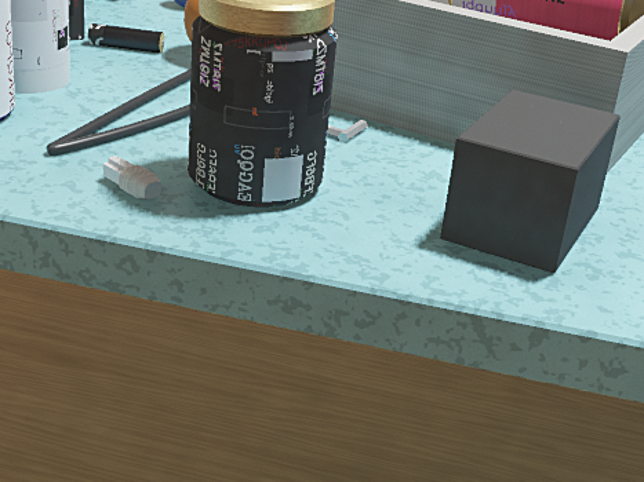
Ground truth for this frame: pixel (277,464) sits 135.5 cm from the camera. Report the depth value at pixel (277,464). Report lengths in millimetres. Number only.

1355

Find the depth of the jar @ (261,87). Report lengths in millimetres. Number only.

478

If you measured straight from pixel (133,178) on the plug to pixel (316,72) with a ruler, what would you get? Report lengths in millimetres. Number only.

103

